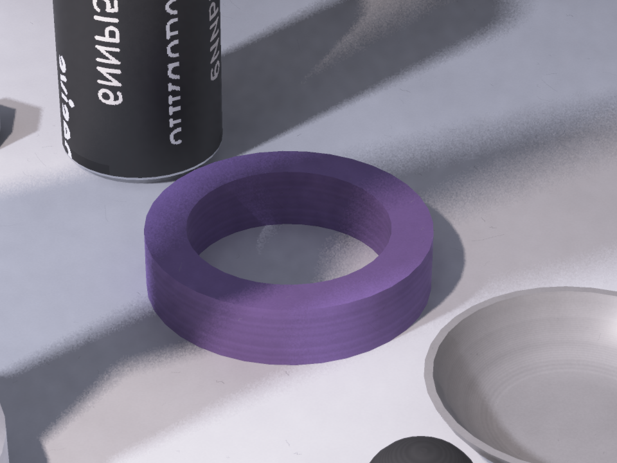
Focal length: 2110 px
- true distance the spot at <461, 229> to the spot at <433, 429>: 125 mm
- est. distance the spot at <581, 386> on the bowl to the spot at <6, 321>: 209 mm
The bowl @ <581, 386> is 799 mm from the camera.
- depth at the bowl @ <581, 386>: 799 mm
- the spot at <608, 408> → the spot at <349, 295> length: 107 mm
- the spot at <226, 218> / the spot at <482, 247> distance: 108 mm
